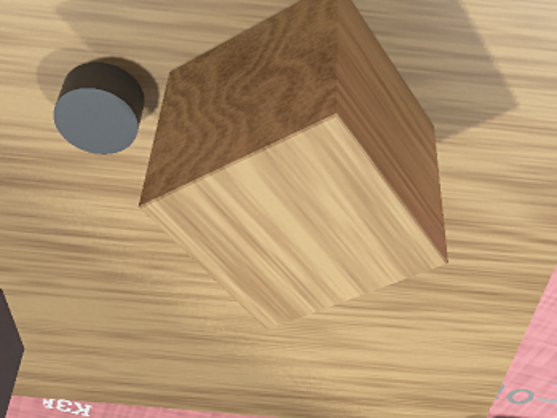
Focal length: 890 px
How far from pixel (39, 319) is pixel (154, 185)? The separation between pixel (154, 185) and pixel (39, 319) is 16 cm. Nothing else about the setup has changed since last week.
16 cm

